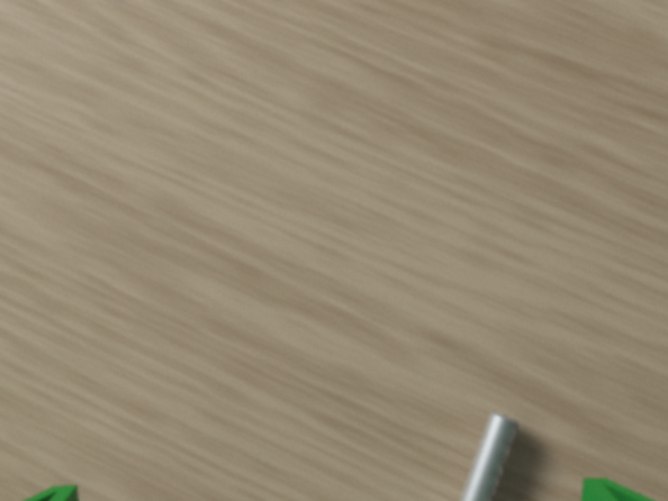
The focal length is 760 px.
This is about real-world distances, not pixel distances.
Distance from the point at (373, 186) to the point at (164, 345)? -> ~53mm
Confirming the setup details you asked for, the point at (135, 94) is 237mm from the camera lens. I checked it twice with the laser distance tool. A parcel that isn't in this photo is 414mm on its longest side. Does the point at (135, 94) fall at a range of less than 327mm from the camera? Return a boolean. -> true
